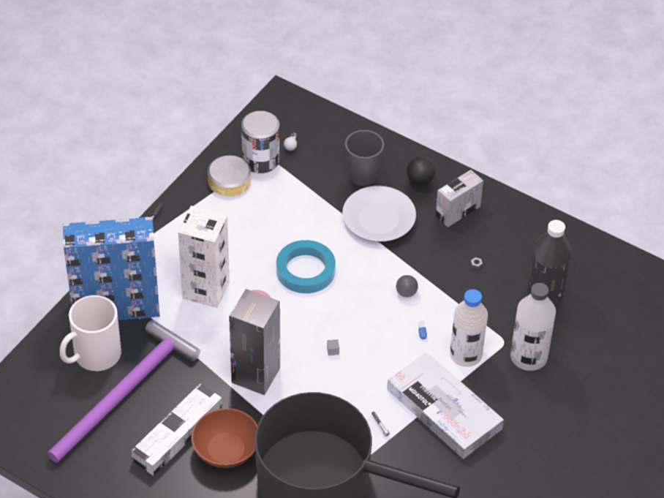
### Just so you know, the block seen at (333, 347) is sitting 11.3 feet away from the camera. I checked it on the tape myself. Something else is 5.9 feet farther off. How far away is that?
17.2 feet

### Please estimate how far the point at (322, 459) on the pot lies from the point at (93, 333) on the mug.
1.5 feet

